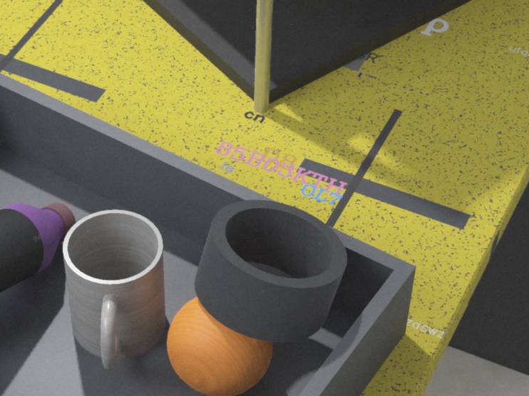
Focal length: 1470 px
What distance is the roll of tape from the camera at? approx. 95.7 centimeters
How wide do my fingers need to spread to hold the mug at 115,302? approx. 6.7 centimeters
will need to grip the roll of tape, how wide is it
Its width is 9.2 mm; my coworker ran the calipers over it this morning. Roughly 9.2 centimeters. The 9.2 mm figure must have the wrong number or unit.
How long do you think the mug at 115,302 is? approx. 10.7 centimeters
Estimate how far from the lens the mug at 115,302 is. approx. 100 centimeters
